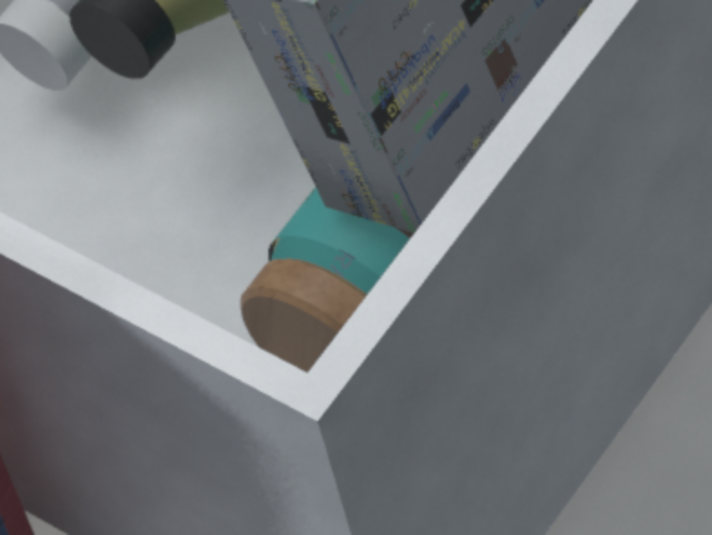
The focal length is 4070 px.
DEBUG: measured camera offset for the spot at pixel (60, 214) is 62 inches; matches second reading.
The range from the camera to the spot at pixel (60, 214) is 62 inches.
